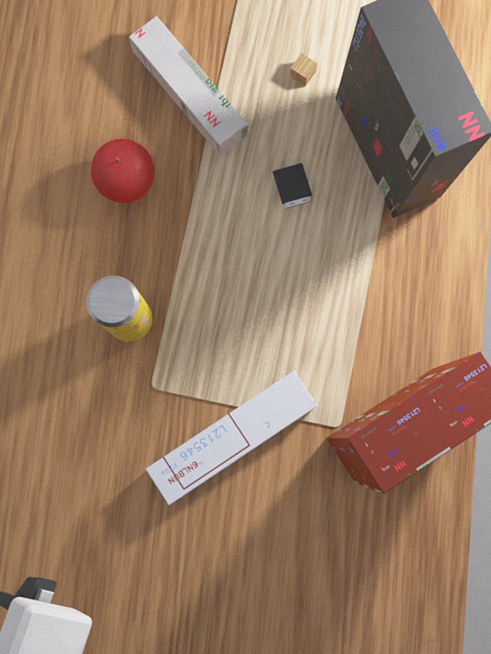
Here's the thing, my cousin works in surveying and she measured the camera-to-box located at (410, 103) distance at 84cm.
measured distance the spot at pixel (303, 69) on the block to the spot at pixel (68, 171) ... 32.9cm
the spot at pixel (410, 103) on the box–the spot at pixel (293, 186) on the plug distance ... 24.9cm
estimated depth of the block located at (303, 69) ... 106.4cm
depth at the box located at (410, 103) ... 84cm
